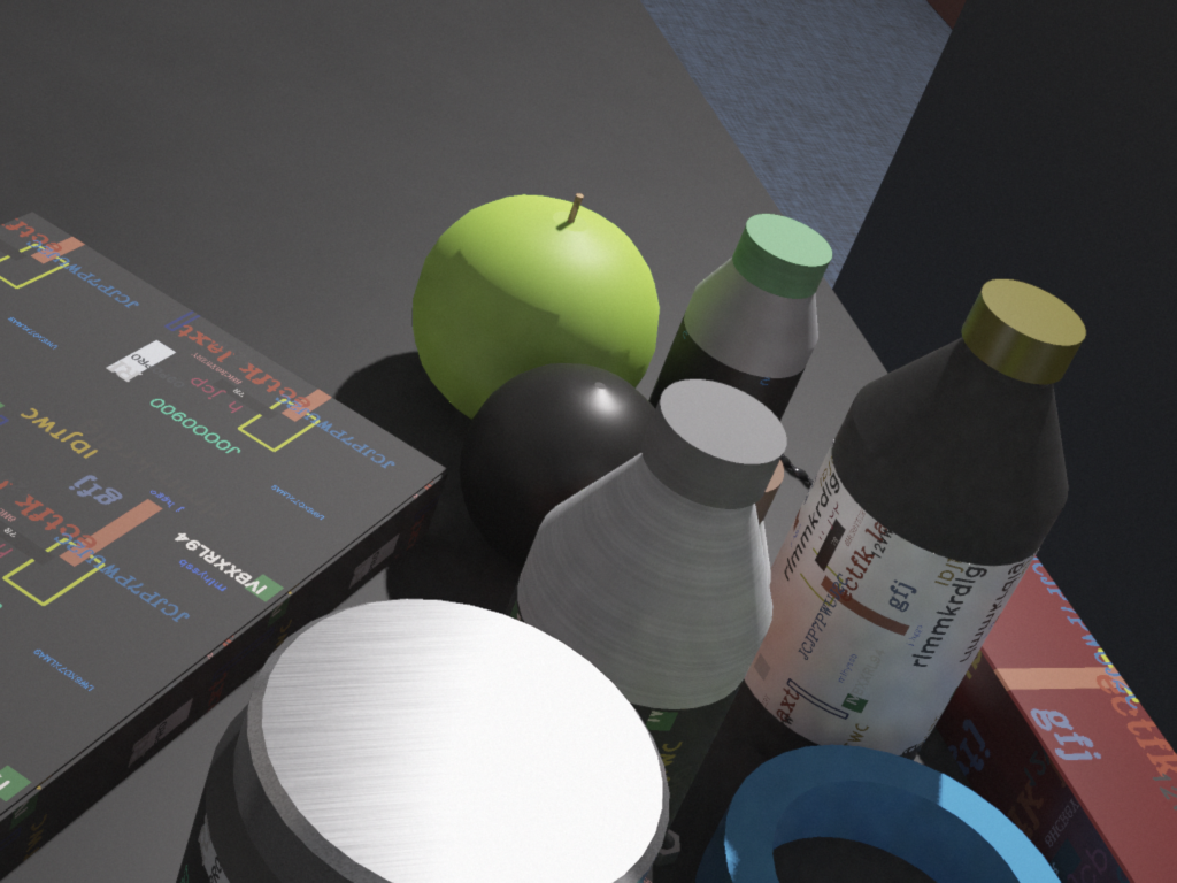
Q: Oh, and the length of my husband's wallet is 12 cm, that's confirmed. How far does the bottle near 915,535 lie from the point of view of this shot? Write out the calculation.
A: Real size ≈ 14.8 cm
Edges: (812, 746), (1040, 289)
Size in the image = √((1040 − 812)² + (746 − 289)²) = 511 px
Focal length ≈ 1940 px
Distance = focal length × real size ÷ size in the image = 1940 × 14.8 ÷ 511 = 56.2 cm
